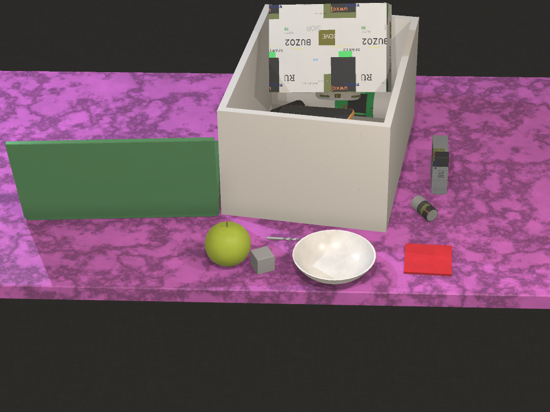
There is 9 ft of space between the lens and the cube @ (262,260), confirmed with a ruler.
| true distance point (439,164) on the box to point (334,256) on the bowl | 1 ft |
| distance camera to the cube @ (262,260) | 9 ft |
